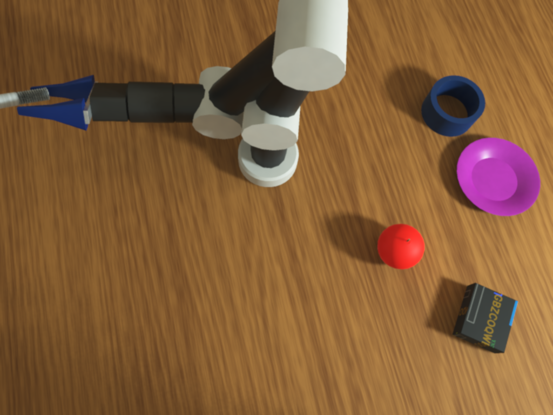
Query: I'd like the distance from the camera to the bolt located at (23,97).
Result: approx. 0.69 m
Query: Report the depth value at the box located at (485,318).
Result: approx. 0.72 m
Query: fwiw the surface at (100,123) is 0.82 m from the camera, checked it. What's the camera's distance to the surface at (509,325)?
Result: approx. 0.71 m
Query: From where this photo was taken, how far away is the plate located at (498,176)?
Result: approx. 0.82 m
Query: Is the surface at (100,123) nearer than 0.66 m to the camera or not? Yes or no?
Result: no
